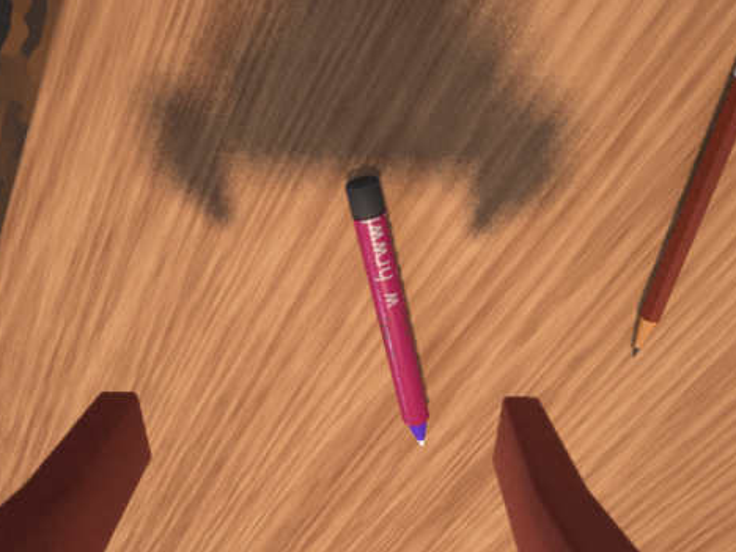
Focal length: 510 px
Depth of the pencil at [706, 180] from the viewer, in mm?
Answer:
~189 mm.
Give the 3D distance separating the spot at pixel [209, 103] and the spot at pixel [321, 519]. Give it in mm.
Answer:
~231 mm.
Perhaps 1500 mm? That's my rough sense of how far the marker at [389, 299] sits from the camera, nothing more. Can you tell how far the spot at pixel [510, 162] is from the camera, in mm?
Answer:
~198 mm.
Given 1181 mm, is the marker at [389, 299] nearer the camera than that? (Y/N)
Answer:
Y.
